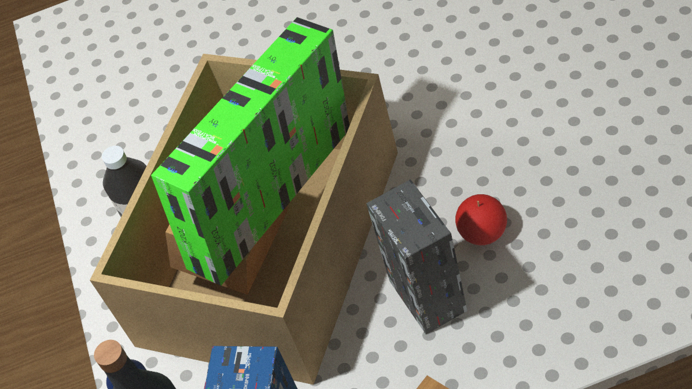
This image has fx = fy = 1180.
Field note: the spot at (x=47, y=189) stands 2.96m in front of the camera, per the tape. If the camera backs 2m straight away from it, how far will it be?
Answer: 4.96m
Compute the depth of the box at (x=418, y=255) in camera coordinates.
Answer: 1.45m
